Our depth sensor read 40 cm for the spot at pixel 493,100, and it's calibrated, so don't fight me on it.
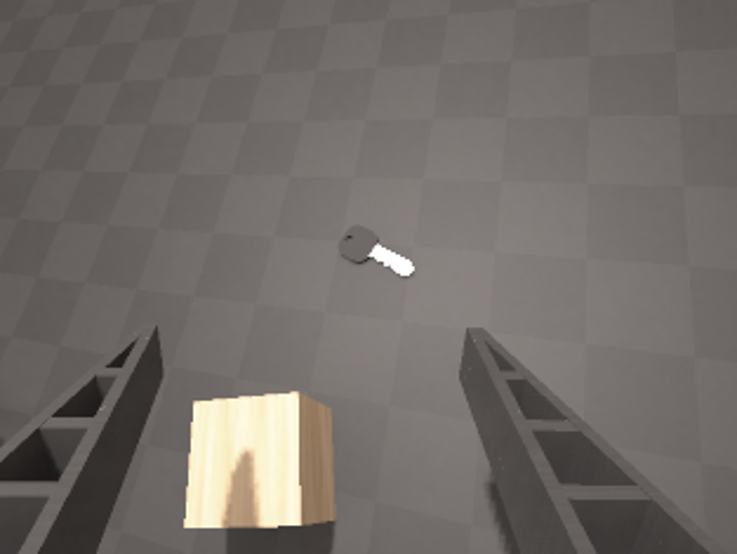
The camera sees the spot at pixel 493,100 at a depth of 40 cm.
